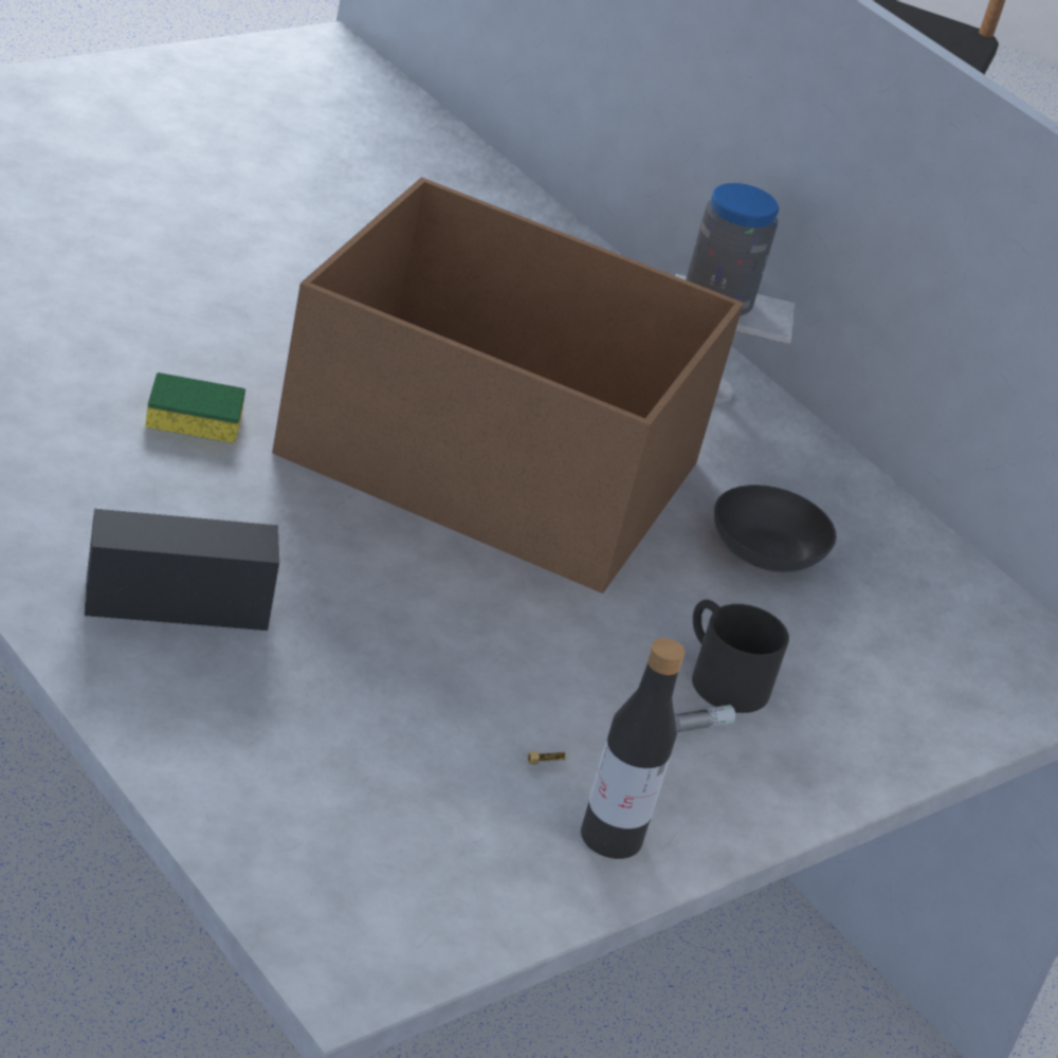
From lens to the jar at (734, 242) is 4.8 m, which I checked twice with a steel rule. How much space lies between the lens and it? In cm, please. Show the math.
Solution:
Distance ≈ 480.0 cm, as given
There's nothing to calculate: the depth is 480.0 cm.
